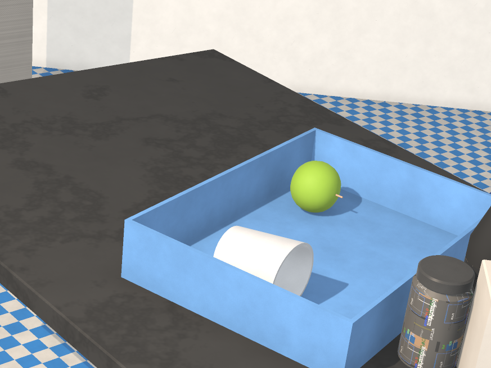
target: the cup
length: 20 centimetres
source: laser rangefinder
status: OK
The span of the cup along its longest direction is 20 centimetres.
